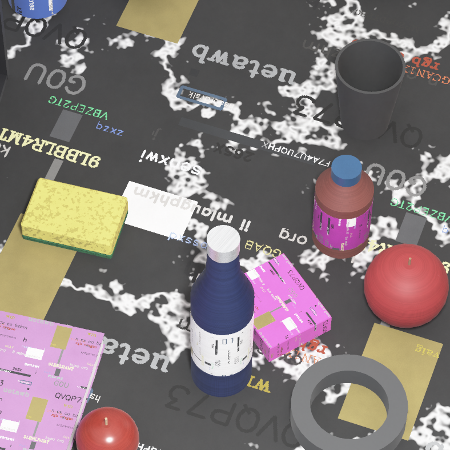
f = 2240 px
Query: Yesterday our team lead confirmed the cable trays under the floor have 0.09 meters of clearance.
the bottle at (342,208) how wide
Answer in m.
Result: about 0.06 meters
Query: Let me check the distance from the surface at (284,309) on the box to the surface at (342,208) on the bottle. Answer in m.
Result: about 0.11 meters
